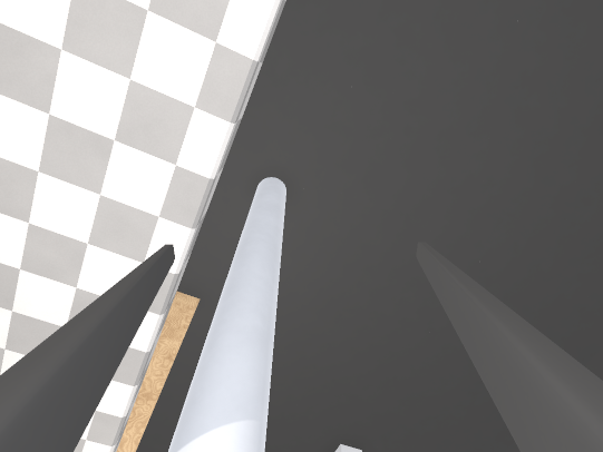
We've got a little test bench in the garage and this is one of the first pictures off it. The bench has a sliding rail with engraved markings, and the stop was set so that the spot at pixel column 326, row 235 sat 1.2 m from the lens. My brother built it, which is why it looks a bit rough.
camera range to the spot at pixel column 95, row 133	0.185 m
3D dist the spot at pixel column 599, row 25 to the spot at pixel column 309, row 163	0.909 m
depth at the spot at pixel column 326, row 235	1.2 m
